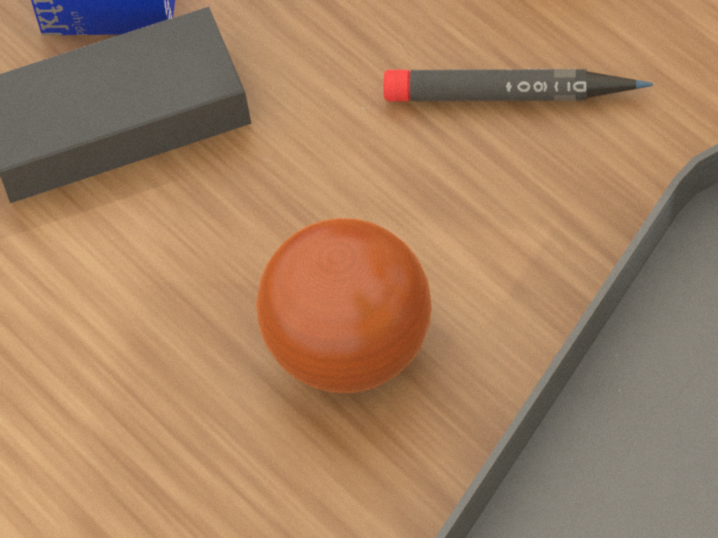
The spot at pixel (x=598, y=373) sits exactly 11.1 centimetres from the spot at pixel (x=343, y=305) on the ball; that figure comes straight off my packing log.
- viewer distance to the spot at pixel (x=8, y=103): 95.1 centimetres
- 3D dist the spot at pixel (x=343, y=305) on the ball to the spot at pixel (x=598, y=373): 11.1 centimetres
